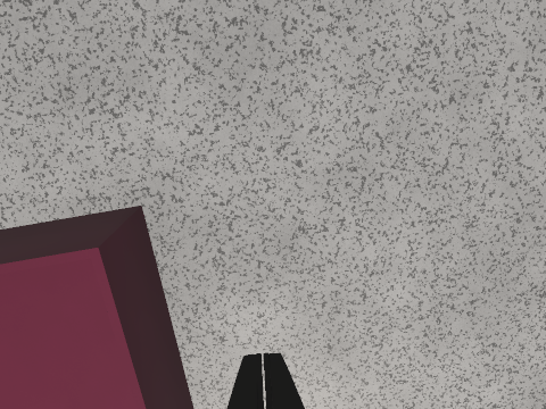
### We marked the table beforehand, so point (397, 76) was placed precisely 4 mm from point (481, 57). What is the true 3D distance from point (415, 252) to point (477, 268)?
About 3.6 cm, straight-line.

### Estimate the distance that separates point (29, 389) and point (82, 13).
Looks like 19.4 cm.

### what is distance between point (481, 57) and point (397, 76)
About 4 cm, going by the photo. Is 4 mm a typo?

